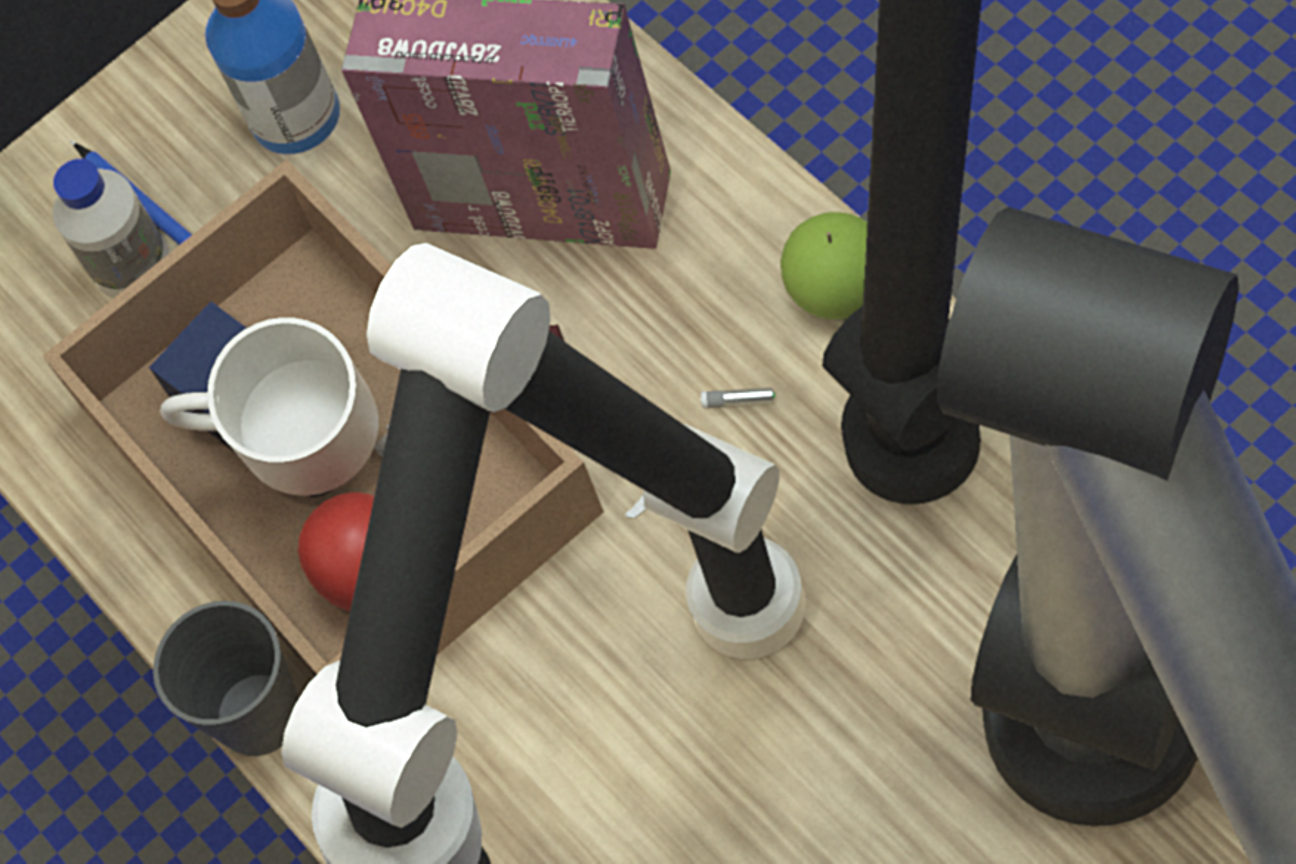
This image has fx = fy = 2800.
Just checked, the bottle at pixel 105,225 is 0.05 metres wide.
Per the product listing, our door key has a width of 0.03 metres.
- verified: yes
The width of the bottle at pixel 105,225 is 0.05 metres.
